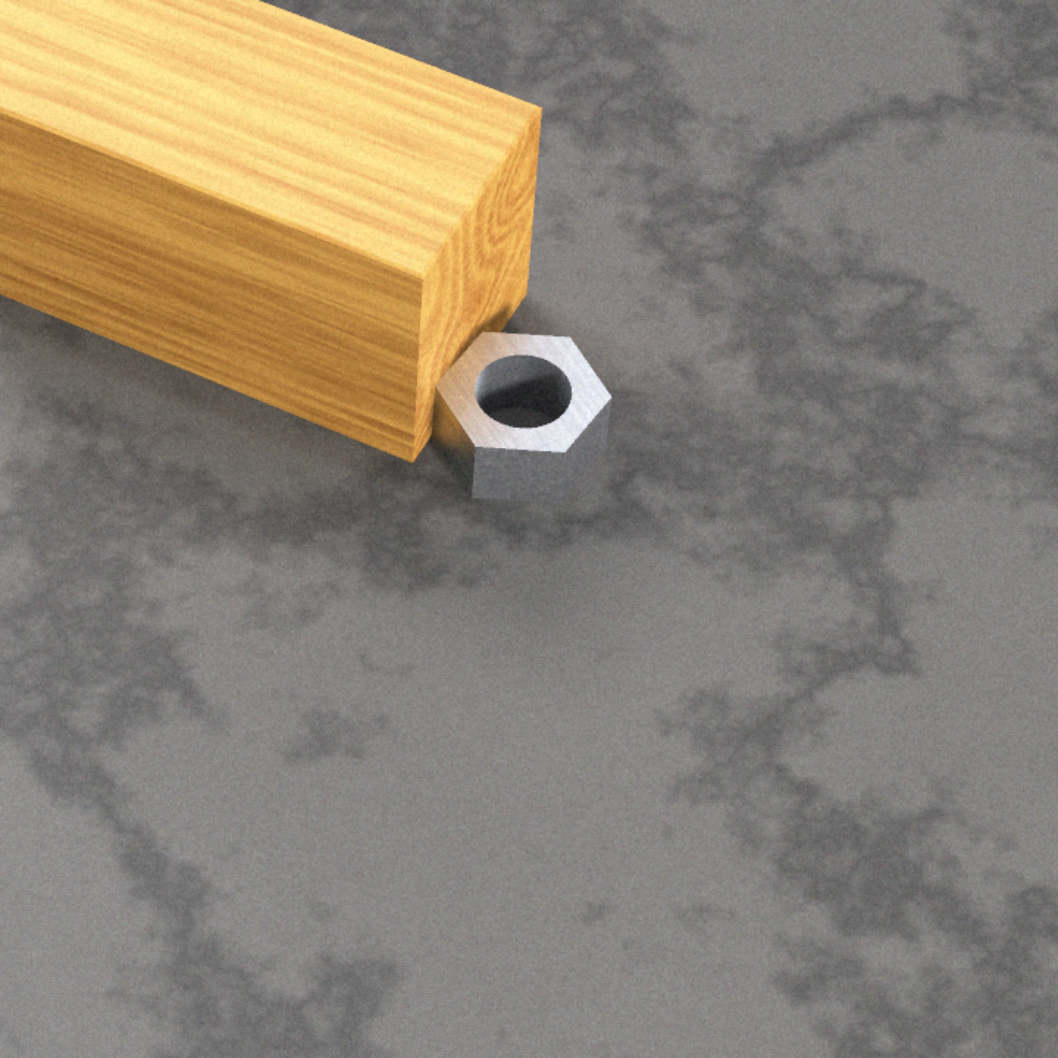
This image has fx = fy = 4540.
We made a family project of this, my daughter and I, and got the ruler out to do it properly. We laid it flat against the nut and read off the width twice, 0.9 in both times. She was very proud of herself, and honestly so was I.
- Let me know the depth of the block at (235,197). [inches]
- That's 23.1 in.
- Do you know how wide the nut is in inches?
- The answer is 0.9 in.
